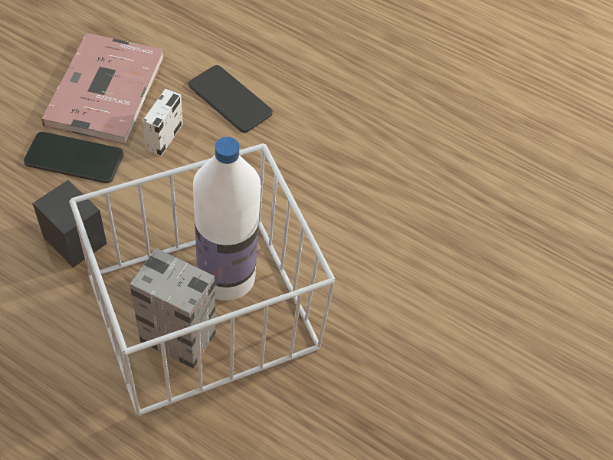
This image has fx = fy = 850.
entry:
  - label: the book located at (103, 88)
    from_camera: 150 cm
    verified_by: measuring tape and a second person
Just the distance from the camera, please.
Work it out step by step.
Distance from the camera ≈ 150.0 cm (as stated)
No estimate is needed, so the answer is 150.0 cm.
